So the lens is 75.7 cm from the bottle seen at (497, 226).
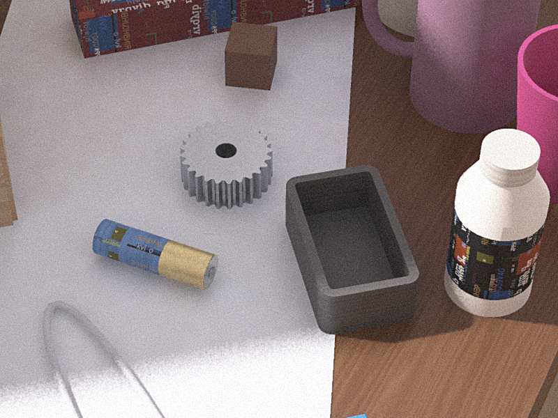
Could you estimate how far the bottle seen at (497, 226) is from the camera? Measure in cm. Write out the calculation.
Depth ≈ 75.7 cm (from the question)
Answer: 75.7 cm
